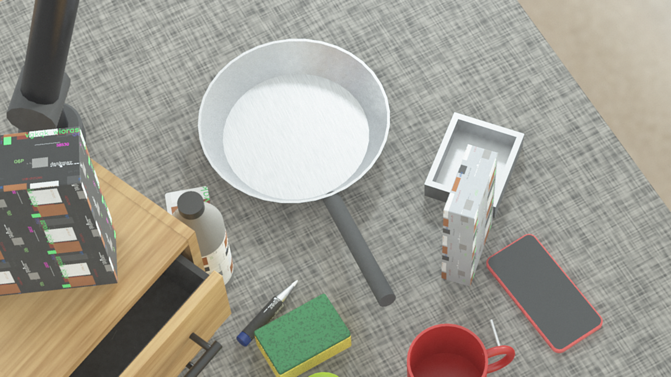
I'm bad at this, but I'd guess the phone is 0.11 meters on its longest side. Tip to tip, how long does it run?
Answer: 0.15 meters
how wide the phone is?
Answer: 0.07 meters
